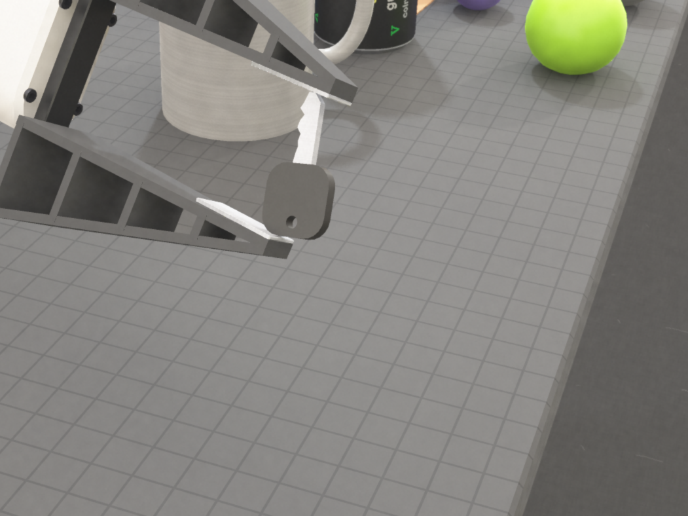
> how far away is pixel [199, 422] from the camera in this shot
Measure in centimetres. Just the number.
46.3
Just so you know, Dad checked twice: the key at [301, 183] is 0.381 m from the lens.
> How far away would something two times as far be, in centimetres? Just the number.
76.2
